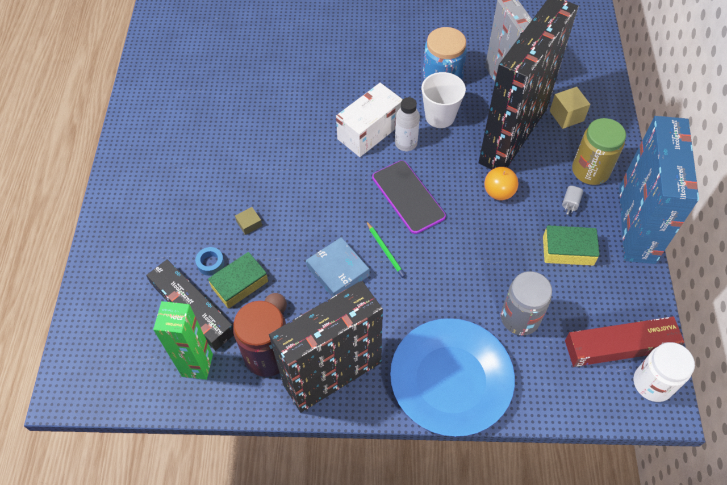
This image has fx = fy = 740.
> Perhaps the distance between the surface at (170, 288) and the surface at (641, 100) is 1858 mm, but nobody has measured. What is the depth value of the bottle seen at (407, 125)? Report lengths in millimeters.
1422 mm.
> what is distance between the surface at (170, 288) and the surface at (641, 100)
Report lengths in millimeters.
1332 mm.
